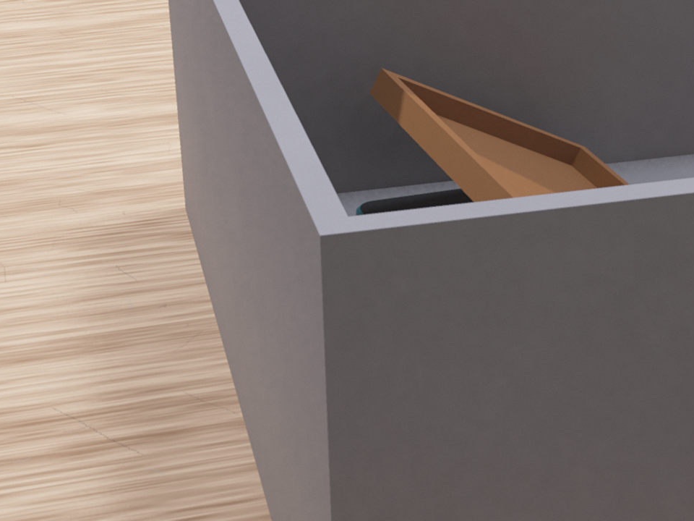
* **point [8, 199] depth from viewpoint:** 0.799 metres.
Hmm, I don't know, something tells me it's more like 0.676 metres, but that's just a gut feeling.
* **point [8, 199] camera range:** 0.799 metres.
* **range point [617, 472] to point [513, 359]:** 0.05 metres.
